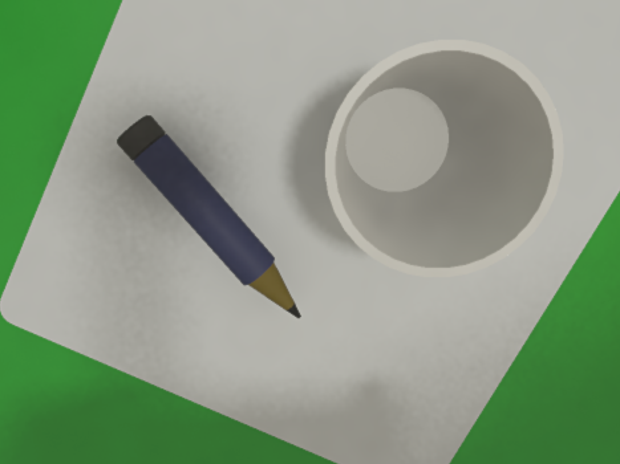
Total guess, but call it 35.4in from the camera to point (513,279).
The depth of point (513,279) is 10.3in.
